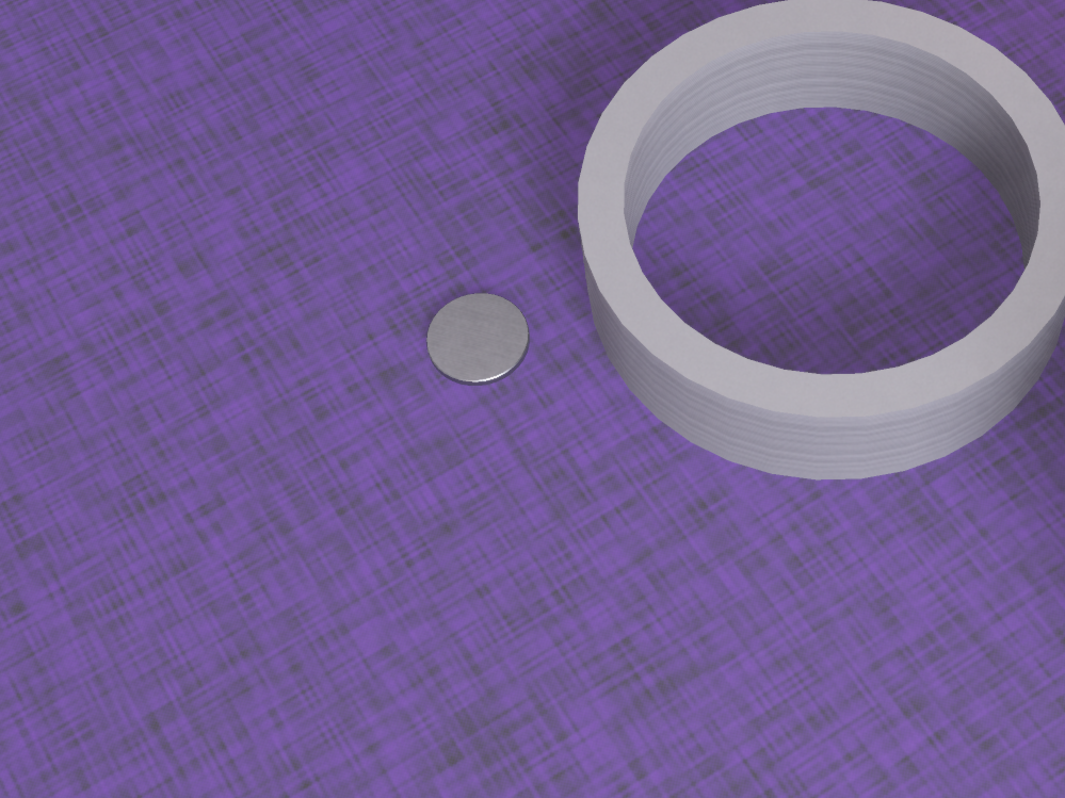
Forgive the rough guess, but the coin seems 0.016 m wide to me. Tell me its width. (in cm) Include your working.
Distance: about 37.2 cm
Edge pixels: (426, 339), (529, 339)
Size in pixels = 529 - 426 = 103 px
Focal length: about 1970 px
Physical size = distance * size in pixels / focal length = 37.2 * 103 / 1970 = 1.9 cm
